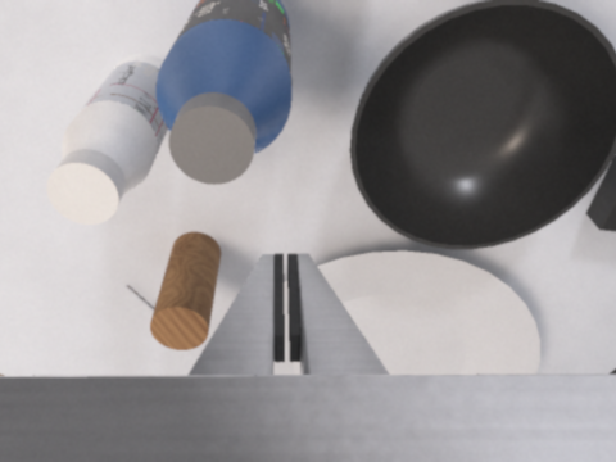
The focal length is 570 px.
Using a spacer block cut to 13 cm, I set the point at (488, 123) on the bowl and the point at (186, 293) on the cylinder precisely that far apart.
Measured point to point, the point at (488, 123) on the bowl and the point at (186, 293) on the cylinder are 13 cm apart.
